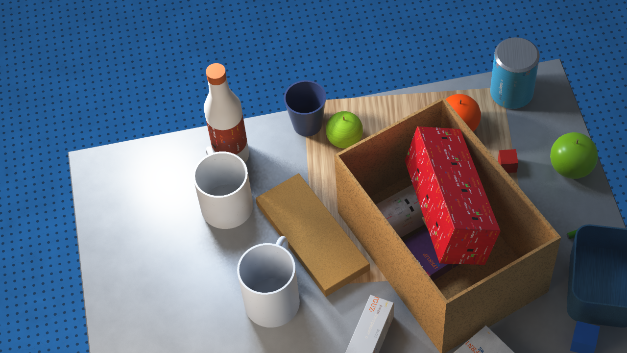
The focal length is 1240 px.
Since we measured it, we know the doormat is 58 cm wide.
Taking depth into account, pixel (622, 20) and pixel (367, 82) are 68 cm apart.
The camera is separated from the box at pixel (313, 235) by 198 cm.
